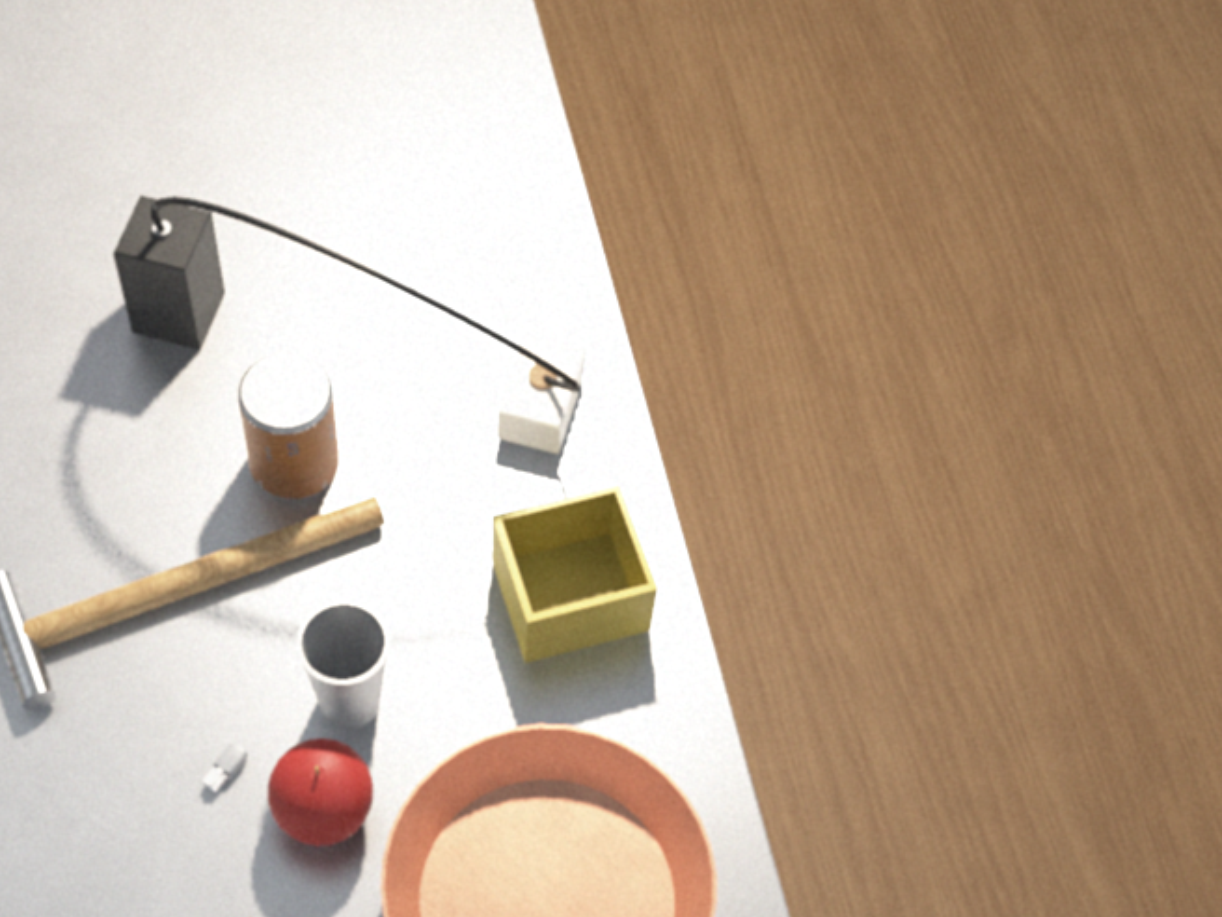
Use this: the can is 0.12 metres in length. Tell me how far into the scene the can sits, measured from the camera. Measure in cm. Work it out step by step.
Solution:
Physical span = 12.0 cm, as given
Edges: (280, 352), (298, 499)
Span in pixels = √((298 - 280)² + (499 - 352)²) = 148 px
Focal length ≈ 2130 px
Depth = focal length × physical span / span in pixels = 2130 × 12.0 / 148 = 172.7 cm
